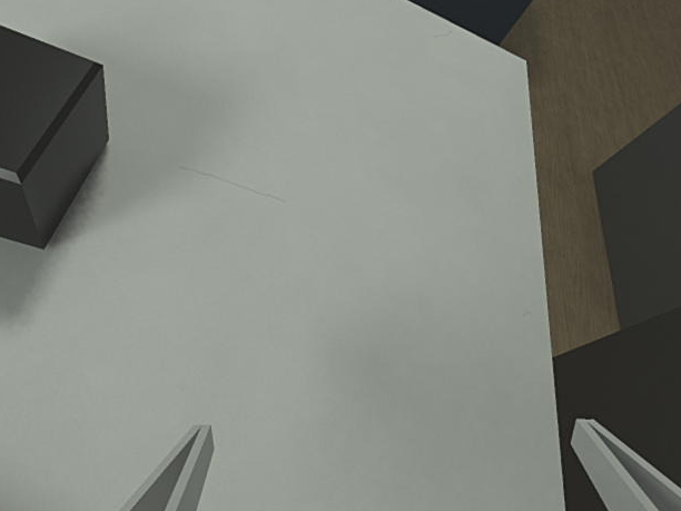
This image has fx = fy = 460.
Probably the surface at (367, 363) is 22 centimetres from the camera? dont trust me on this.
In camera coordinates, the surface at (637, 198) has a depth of 144.7 centimetres.
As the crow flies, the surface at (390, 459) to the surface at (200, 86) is 14.3 centimetres.
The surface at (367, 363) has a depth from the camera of 14.1 centimetres.
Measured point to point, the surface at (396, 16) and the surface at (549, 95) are 187.4 centimetres apart.
